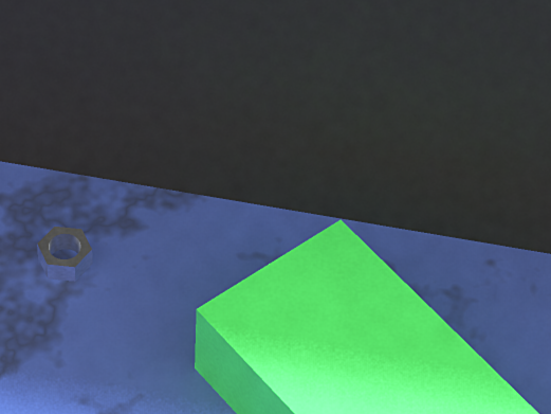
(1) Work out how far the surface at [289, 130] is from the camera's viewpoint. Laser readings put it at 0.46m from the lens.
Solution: 0.46m.
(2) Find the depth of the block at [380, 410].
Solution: 0.43m.
